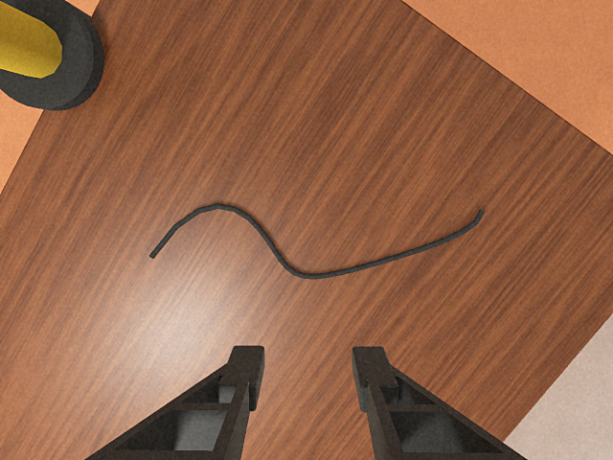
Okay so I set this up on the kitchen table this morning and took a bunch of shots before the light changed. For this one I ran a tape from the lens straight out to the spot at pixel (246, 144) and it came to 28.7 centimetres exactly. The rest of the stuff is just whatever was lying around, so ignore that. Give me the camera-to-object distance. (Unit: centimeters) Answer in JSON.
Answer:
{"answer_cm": 28.7}
